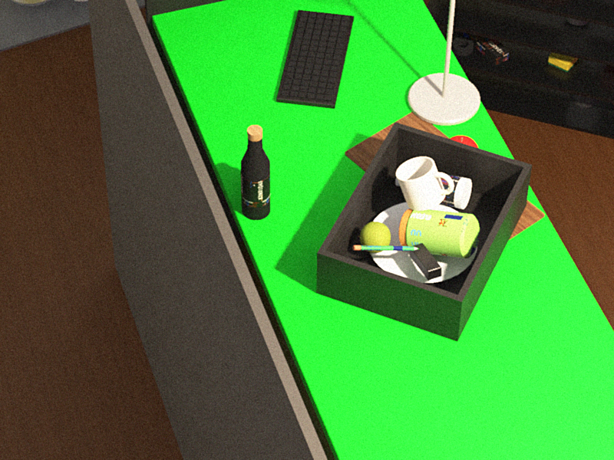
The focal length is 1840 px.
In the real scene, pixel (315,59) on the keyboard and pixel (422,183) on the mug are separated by 0.58 m, point to point.
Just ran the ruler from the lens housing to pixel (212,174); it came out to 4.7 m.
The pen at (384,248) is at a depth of 3.63 m.
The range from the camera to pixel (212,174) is 4.7 m.
